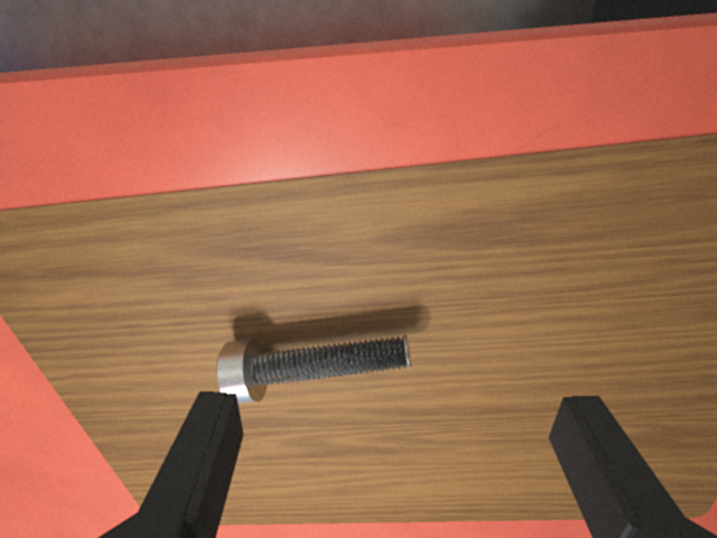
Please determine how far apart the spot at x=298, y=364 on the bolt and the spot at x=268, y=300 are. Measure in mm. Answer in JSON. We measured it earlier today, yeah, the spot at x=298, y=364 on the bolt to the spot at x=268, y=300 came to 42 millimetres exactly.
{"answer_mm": 42}
